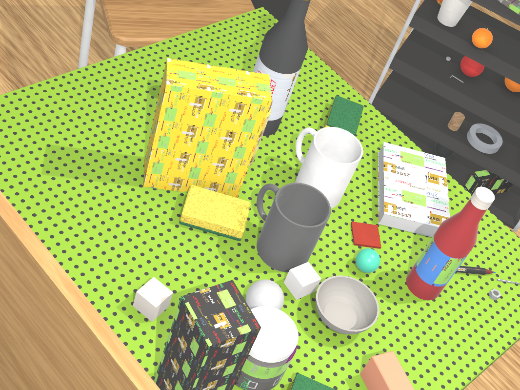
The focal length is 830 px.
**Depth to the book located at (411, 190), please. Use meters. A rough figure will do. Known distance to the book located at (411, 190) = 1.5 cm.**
1.5 cm can't be right. It looks like about 1.5 m.

